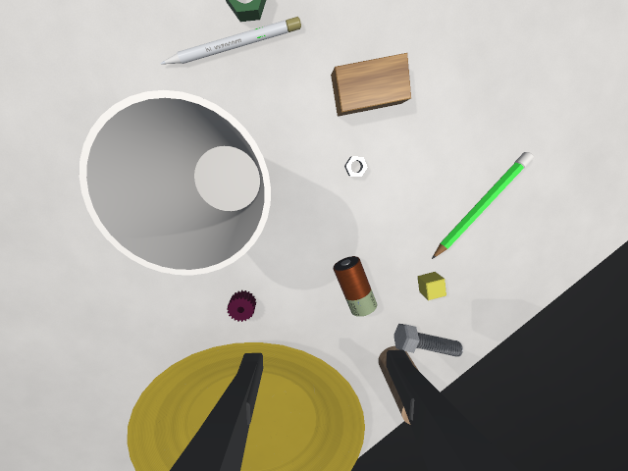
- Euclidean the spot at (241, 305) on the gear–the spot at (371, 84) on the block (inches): 8.3
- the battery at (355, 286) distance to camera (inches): 9.1
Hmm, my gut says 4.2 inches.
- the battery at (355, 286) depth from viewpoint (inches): 9.1
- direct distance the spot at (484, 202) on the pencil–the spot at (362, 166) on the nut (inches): 4.7
